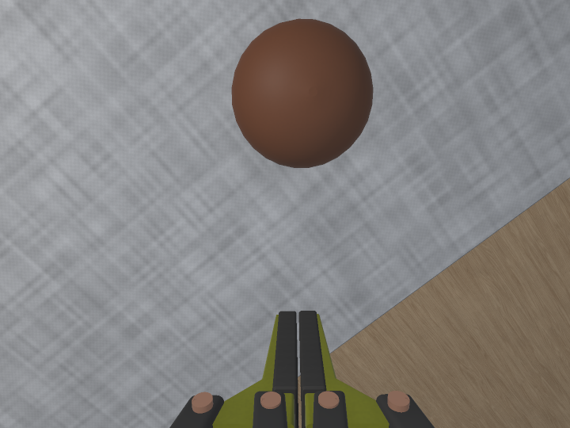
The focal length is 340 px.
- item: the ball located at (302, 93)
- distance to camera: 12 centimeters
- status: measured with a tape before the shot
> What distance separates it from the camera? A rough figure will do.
12 centimeters
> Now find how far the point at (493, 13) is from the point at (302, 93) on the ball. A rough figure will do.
approx. 13 centimeters
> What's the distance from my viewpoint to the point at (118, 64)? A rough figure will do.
approx. 17 centimeters
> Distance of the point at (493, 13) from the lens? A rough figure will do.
approx. 18 centimeters
